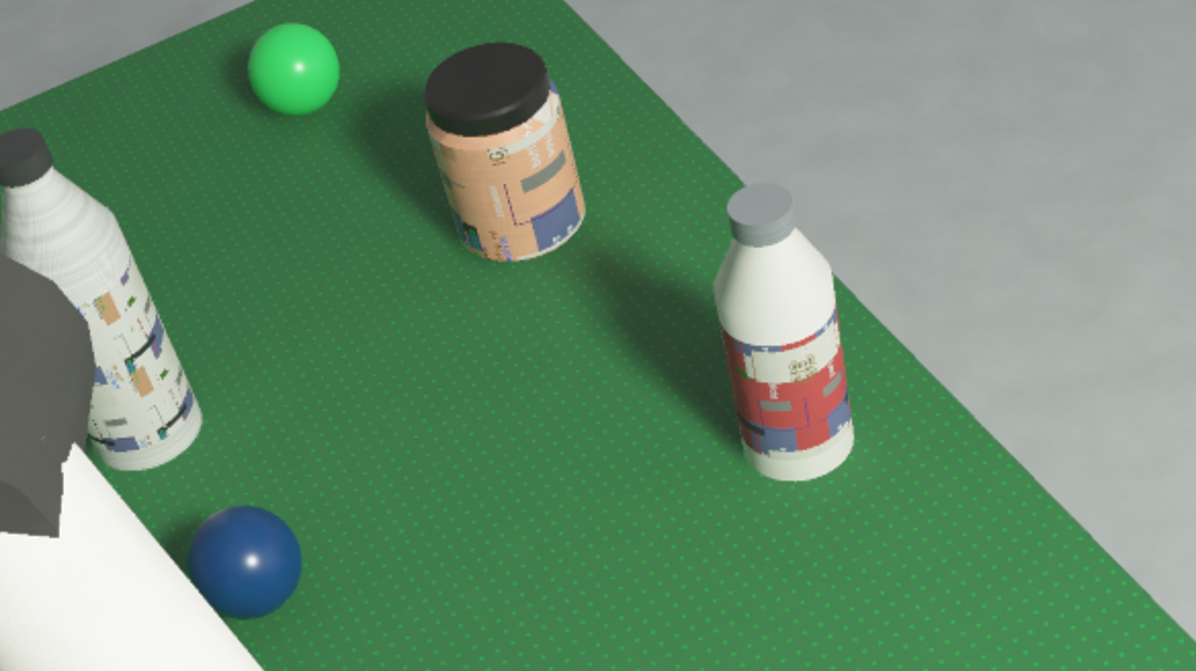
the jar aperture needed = 3 in
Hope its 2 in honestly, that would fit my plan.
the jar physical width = 3 in
